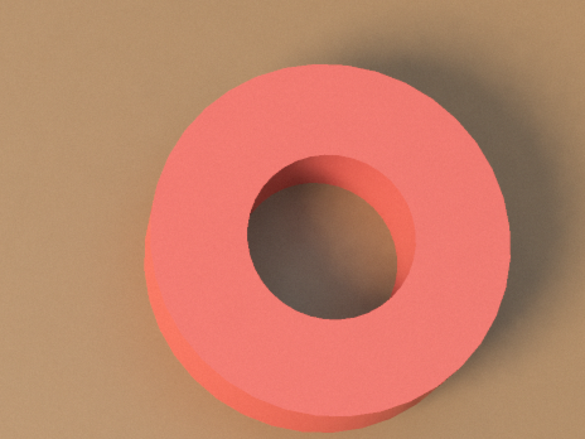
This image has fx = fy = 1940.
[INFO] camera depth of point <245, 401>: 36.1 cm
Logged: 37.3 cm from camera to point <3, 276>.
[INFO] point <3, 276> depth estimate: 37.3 cm
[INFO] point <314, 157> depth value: 36.8 cm
